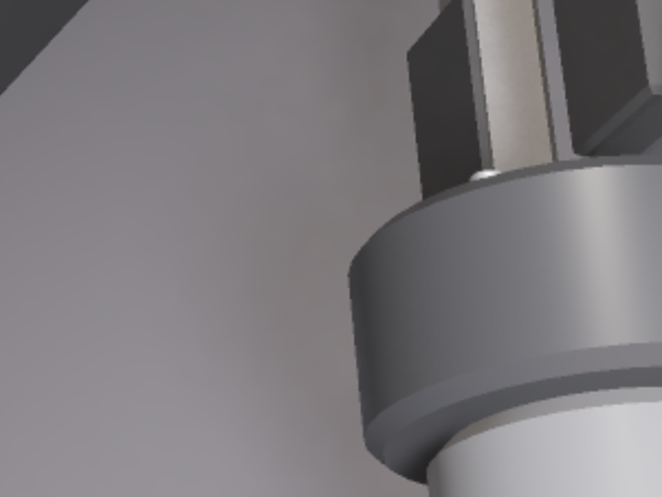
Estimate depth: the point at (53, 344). approximately 39.8cm
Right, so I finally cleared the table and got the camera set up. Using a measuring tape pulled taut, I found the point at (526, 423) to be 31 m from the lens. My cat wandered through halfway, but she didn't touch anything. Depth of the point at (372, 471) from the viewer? approximately 39cm
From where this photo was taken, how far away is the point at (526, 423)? It looks closer to 30.6cm, so I'd double-check that 31 m.
